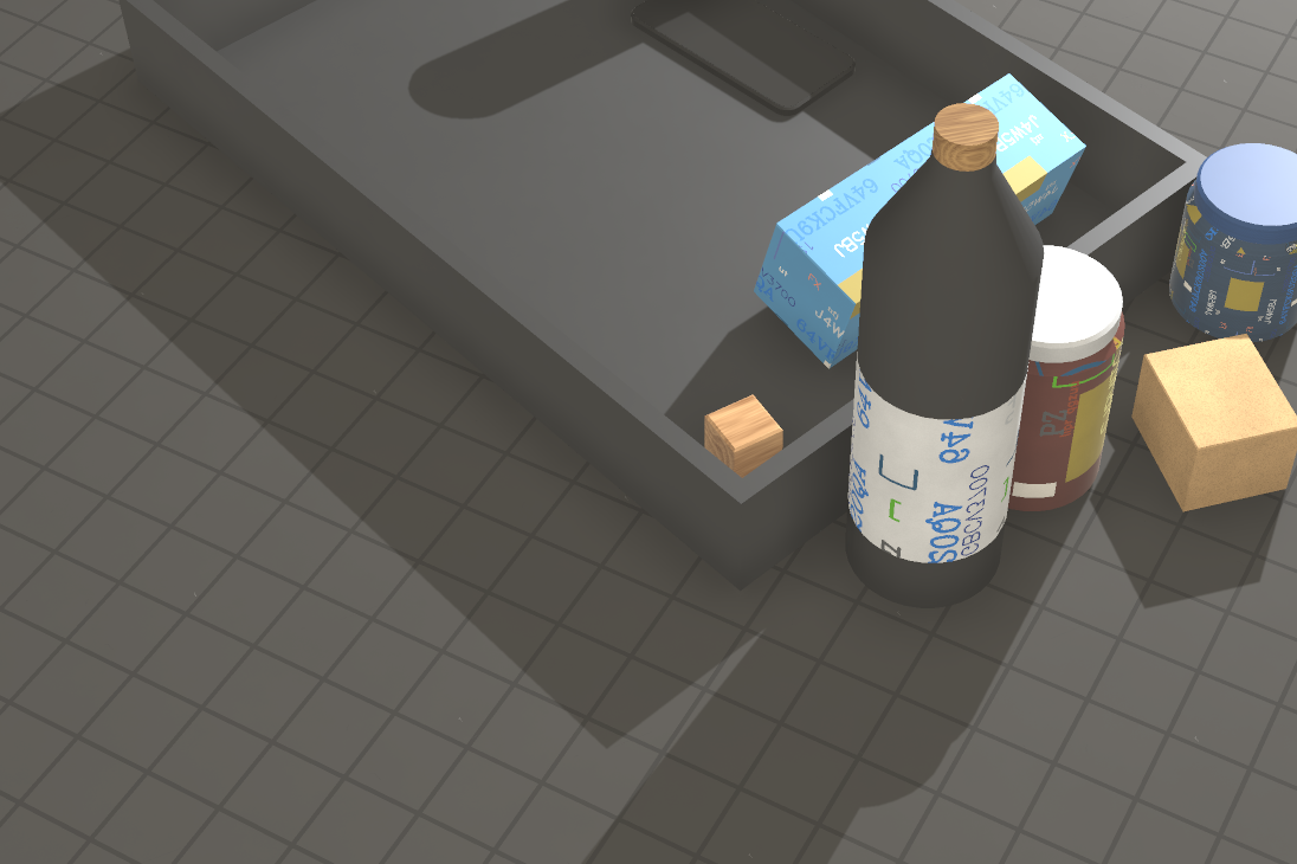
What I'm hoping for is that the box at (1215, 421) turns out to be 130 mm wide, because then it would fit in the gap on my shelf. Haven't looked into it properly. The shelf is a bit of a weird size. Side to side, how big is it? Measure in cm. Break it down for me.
Depth ~ 130.2 cm
Edge pixels: (1144, 437), (1289, 405)
Size in pixels = sqrt((1289 - 1144)**2 + (437 - 405)**2) = 148 px
Focal length ~ 2270 px
Actual size = depth * size in pixels / focal length = 130.2 * 148 / 2270 = 8.5 cm
